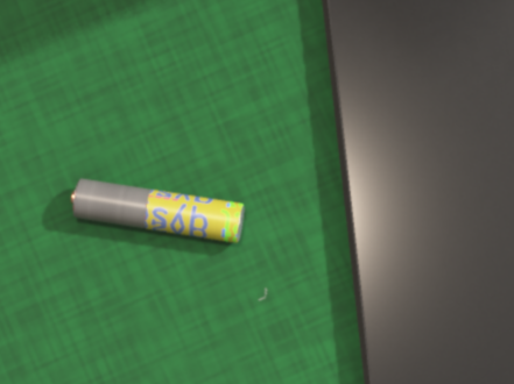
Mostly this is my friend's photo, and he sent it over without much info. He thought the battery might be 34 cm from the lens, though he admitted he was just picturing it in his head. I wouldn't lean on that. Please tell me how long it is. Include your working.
Distance from the camera: about 60.5 cm
Opposite edges: (71, 196), (241, 223)
Size in the image = sqrt((241 - 71)^2 + (223 - 196)^2) = 172 px
Focal length: about 2300 px
Actual size = distance from the camera * size in the image / focal length = 60.5 * 172 / 2300 = 4.5 cm
